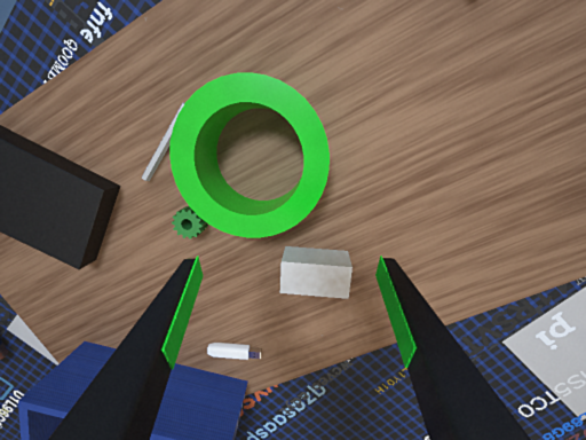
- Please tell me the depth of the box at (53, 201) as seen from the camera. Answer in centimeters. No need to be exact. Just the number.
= 24
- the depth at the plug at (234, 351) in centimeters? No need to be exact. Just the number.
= 29
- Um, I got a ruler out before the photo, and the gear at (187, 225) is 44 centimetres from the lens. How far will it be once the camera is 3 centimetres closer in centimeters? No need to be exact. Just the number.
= 41
